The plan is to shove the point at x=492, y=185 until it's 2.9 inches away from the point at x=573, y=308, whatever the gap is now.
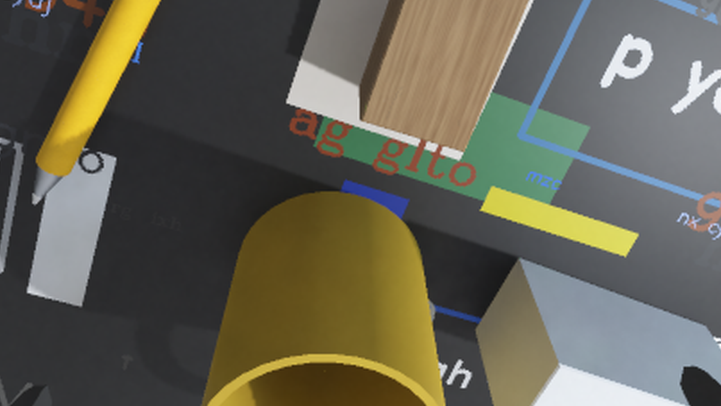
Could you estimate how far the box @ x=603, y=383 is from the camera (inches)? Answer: 10.4 inches.
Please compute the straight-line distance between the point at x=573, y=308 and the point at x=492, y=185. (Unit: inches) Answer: 2.4 inches
